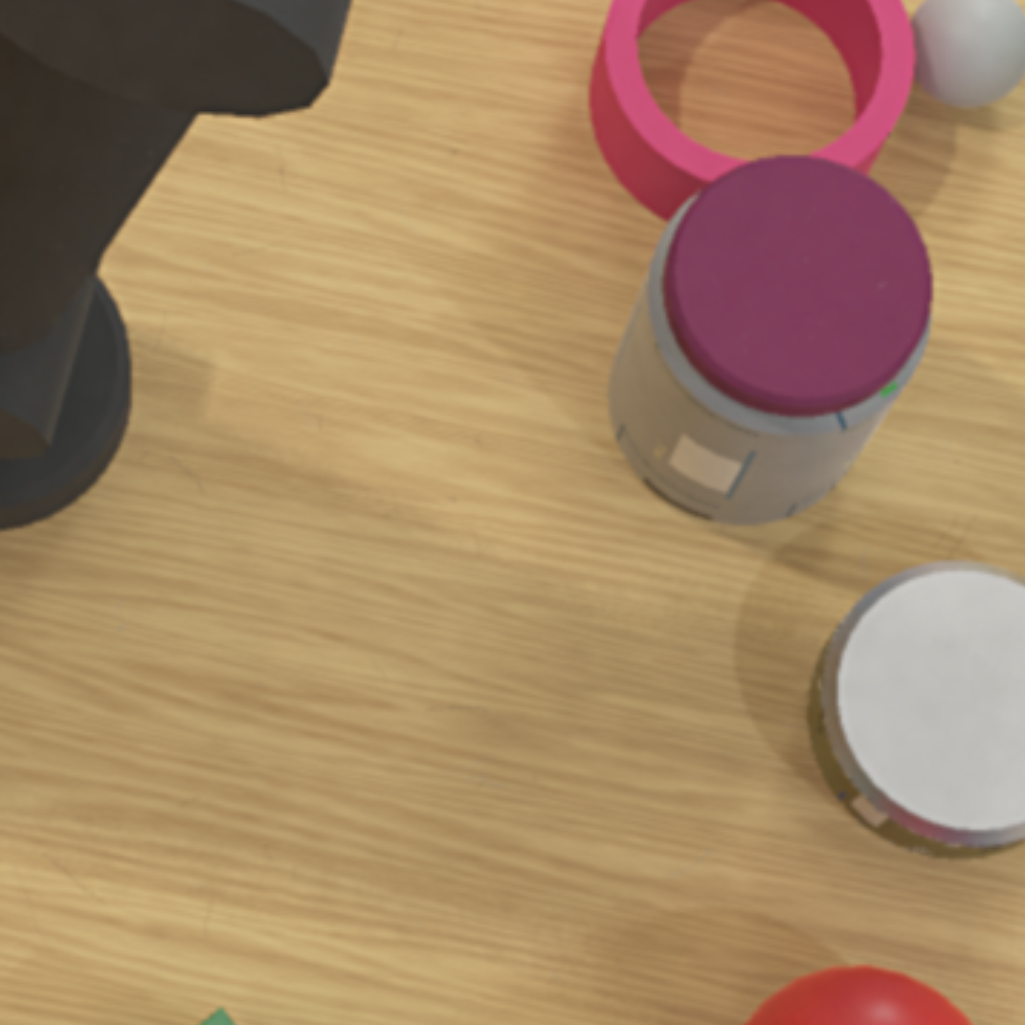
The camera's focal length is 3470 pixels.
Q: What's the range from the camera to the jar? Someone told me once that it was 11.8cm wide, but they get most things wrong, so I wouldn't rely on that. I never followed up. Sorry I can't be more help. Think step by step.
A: Actual size ≈ 7.6 cm
Edge pixels: (647, 279), (891, 401)
Apparent size = sqrt((891 - 647)^2 + (401 - 279)^2) = 273 px
Distance from the camera = focal length * actual size / apparent size = 3470 * 7.6 / 273 = 96.6 cm
